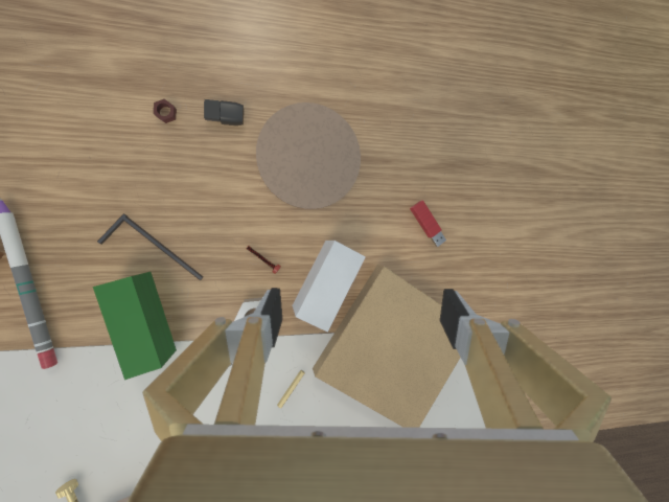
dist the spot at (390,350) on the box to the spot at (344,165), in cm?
18.3

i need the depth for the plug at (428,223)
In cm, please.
32.7

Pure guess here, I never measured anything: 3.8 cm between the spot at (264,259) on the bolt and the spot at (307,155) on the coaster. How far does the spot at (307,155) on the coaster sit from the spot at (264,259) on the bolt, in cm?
10.6

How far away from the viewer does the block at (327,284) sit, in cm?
27.1

